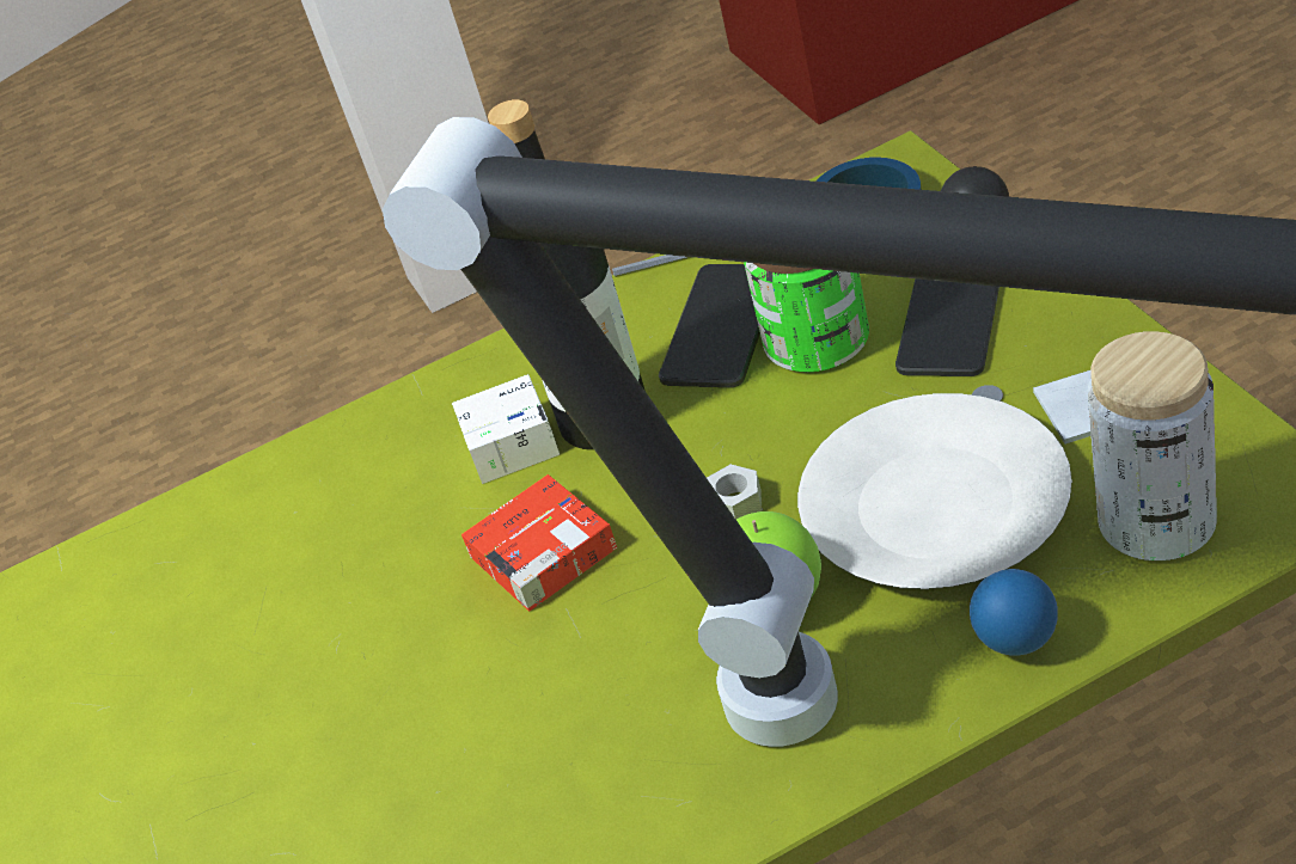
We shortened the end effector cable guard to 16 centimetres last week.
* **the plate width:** 19 centimetres
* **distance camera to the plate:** 135 centimetres
